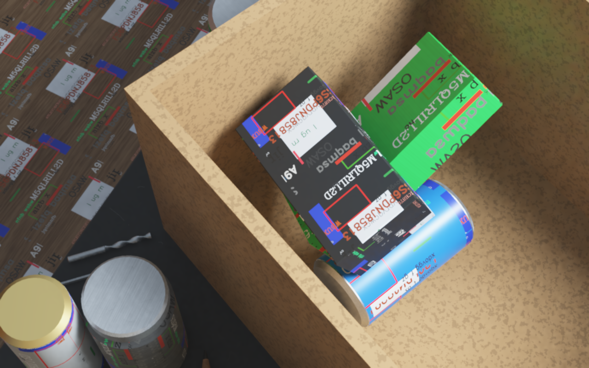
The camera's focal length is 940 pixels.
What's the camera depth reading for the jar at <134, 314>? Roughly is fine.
around 65 centimetres

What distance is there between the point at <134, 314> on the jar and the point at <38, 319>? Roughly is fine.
around 6 centimetres

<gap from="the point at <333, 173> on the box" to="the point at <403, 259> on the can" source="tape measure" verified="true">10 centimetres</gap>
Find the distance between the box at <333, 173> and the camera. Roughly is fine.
around 67 centimetres

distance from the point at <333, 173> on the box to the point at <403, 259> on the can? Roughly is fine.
10 centimetres

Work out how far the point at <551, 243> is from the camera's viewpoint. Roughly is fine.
around 79 centimetres

